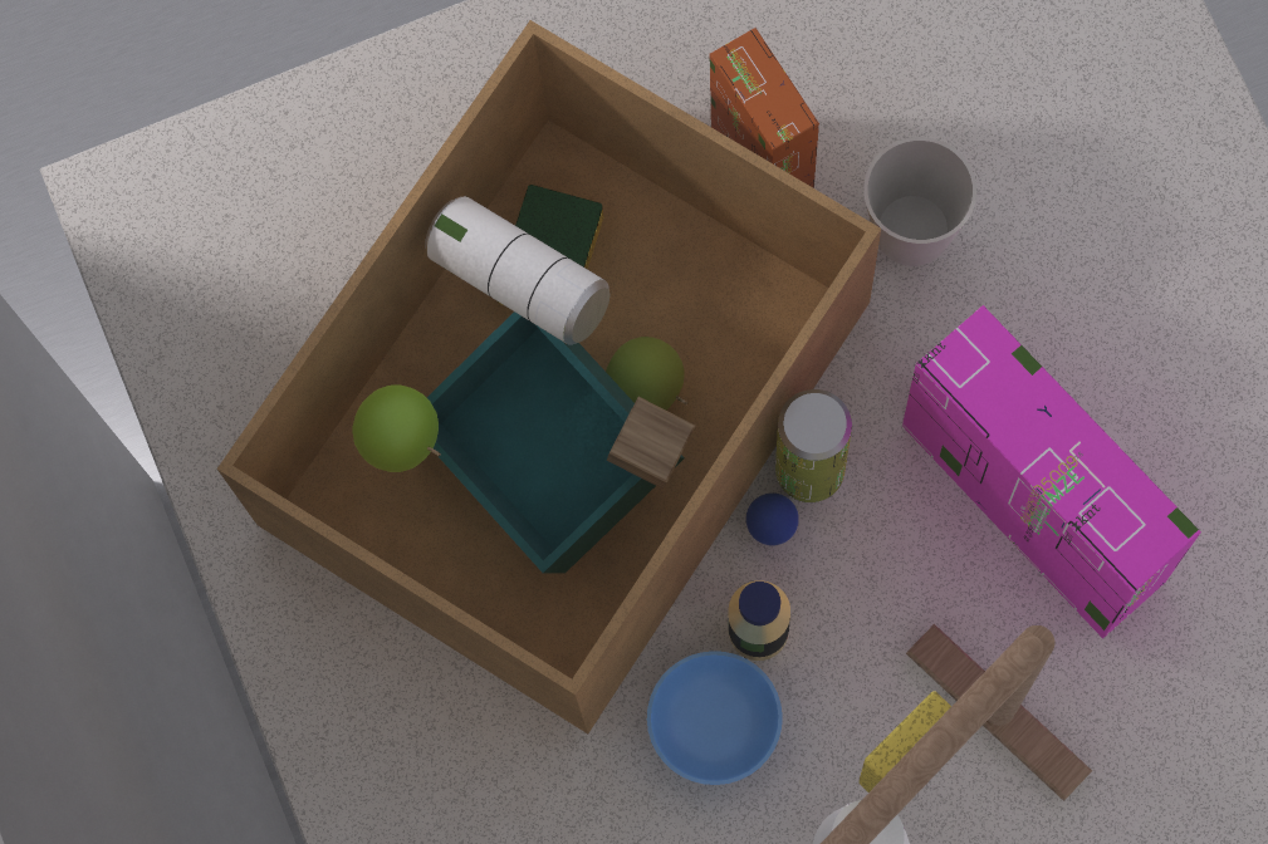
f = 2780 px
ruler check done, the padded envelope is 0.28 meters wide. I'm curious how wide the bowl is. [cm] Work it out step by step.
Depth ≈ 205.5 cm
Edge pixels: (667, 670), (762, 765)
Size in pixels = √((762 - 667)² + (765 - 670)²) = 134 px
Actual size = depth × size in pixels / focal length = 205.5 × 134 / 2780 = 9.9 cm
